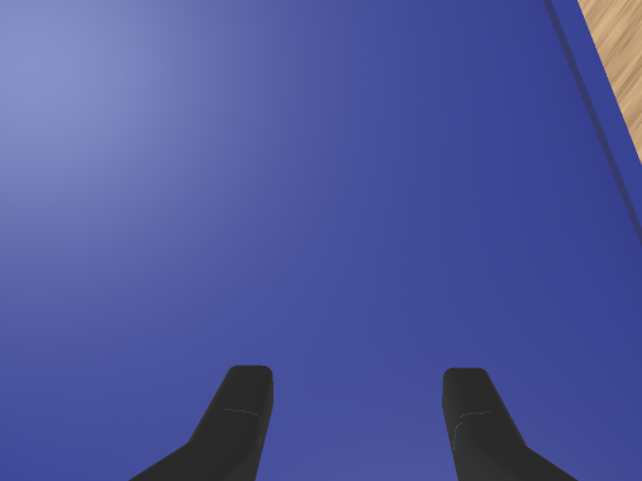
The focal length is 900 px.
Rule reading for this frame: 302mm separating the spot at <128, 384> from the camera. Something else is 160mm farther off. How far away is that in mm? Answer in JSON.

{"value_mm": 462}

